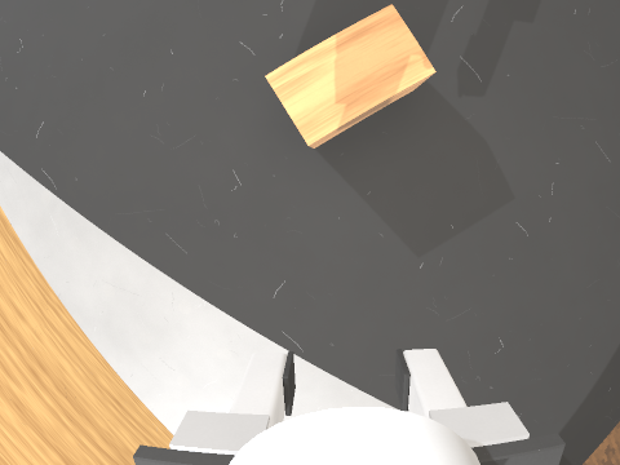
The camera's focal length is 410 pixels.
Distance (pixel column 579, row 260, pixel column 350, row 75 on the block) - 20.2 cm
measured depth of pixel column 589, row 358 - 25.6 cm
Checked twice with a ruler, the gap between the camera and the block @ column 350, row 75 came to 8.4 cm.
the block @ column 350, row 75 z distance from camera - 8.4 cm
